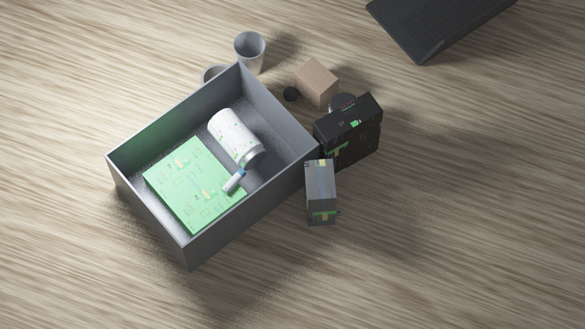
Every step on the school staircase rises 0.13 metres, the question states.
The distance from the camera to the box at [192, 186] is 2.49 metres.
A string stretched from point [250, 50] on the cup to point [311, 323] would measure 0.73 metres.
